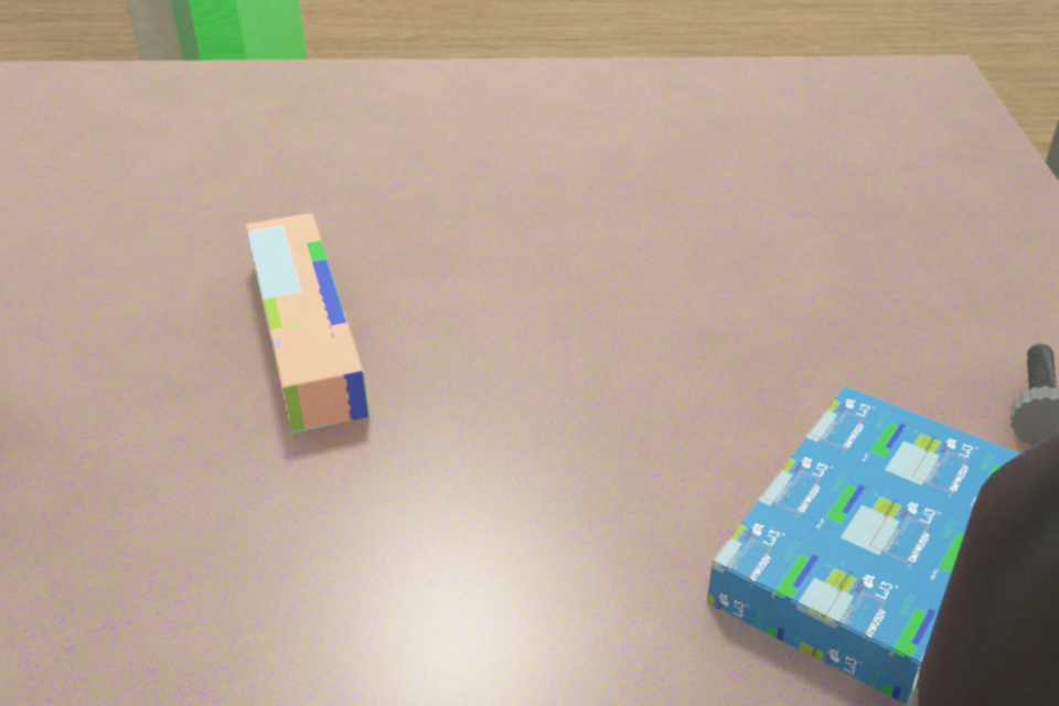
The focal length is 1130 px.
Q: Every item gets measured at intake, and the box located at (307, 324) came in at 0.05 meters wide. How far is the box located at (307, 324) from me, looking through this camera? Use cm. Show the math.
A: Real size ≈ 5.0 cm (given)
Edge pixels: (268, 329), (343, 312)
Apparent size = √((343 - 268)² + (329 - 312)²) = 77 px
Distance from the camera = focal length · real size / apparent size = 1130 · 5.0 / 77 = 73.4 cm
